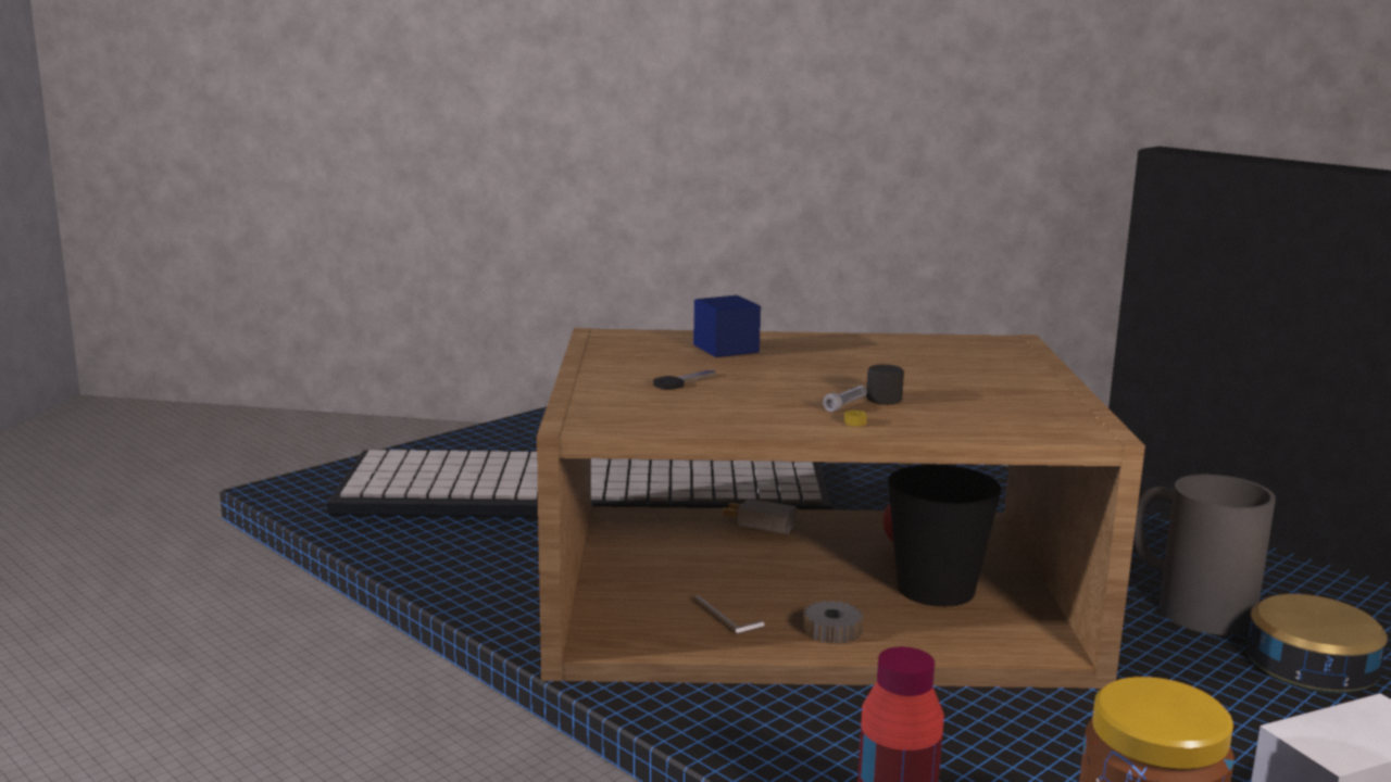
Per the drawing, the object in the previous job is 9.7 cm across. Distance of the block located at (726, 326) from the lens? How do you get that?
Actual size ≈ 5.1 cm
Edges: (693, 325), (760, 325)
Size in pixels = 760 - 693 = 67 px
Focal length ≈ 1330 px
Distance = focal length × actual size / size in pixels = 1330 × 5.1 / 67 = 101.2 cm
